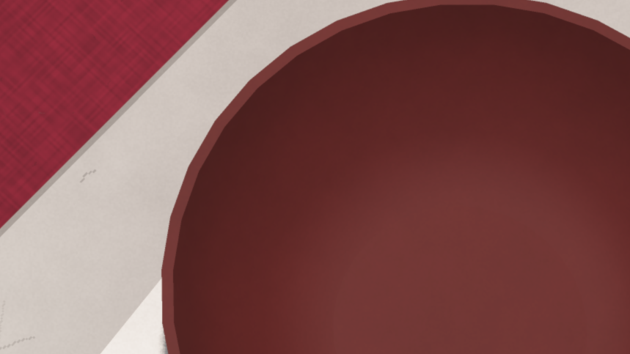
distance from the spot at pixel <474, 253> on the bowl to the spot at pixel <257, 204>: 6.2 centimetres.
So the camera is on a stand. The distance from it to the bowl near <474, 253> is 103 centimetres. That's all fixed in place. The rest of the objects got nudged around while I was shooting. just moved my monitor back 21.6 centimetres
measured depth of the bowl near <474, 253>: 103 centimetres.
